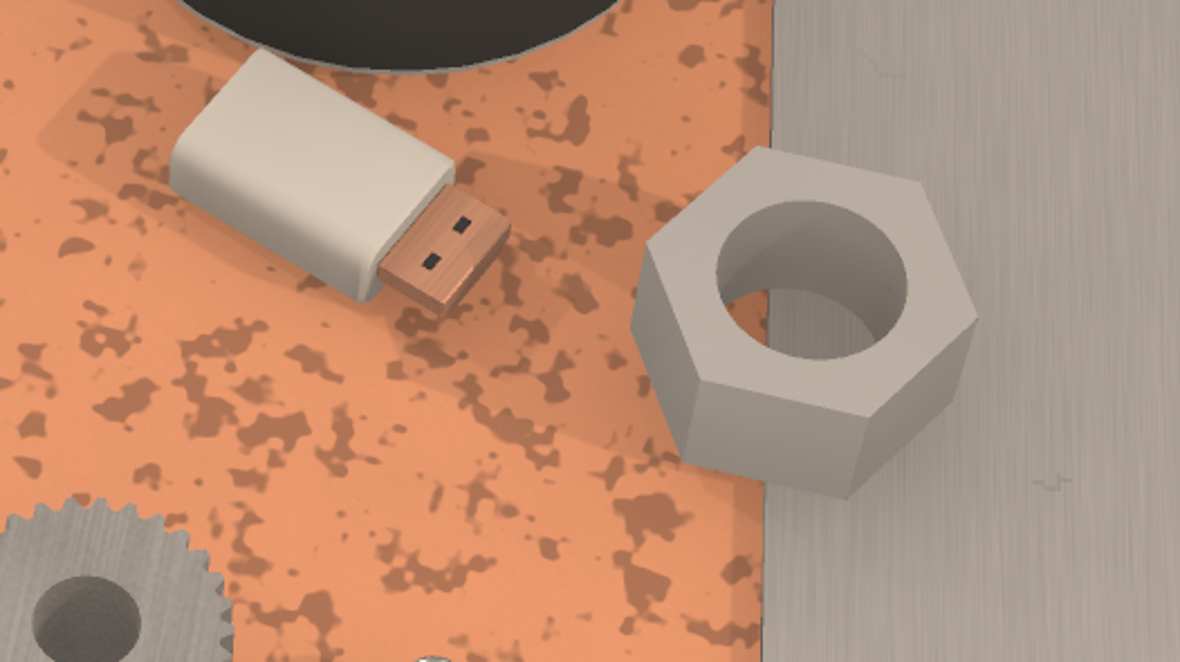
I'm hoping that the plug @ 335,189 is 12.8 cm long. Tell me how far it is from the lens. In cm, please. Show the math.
Real size ≈ 3.7 cm
Edge pixels: (204, 110), (479, 275)
Apparent size = √((479 − 204)² + (275 − 110)²) = 321 px
Focal length ≈ 4810 px
Depth = focal length × real size / apparent size = 4810 × 3.7 / 321 = 55.4 cm
